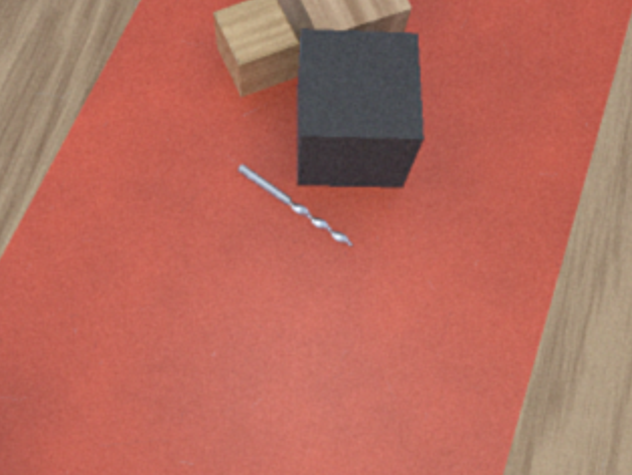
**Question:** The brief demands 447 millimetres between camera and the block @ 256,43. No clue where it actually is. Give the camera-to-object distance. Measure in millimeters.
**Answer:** 333 millimetres.

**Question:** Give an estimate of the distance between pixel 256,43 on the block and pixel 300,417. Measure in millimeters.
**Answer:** 167 millimetres.

